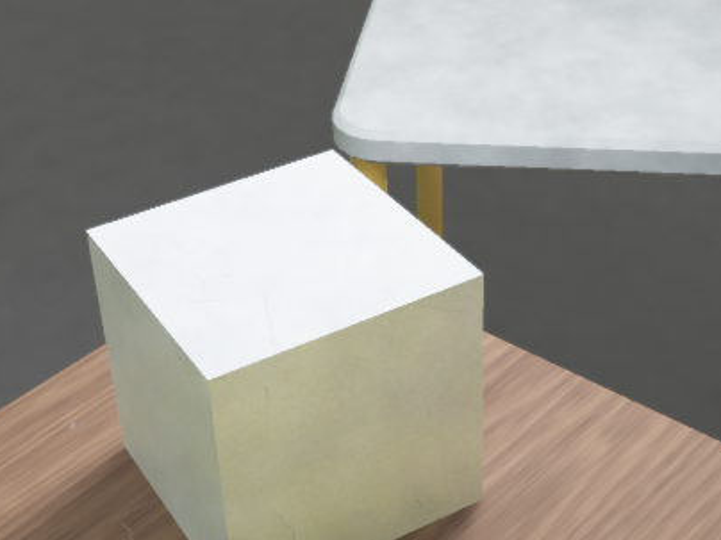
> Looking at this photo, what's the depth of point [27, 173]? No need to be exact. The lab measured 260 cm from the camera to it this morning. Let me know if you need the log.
260 cm.
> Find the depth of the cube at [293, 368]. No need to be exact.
29 cm.
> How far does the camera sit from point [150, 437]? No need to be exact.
34 cm.
